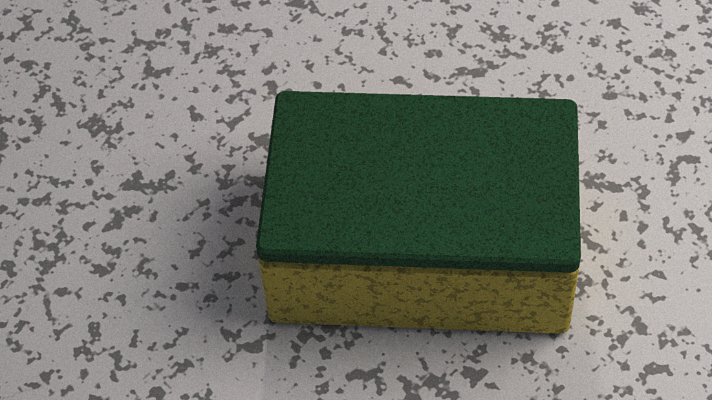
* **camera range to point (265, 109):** 47 cm
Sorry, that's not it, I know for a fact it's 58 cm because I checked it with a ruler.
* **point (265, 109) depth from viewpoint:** 58 cm
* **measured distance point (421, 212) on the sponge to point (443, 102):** 5 cm
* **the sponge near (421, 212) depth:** 49 cm
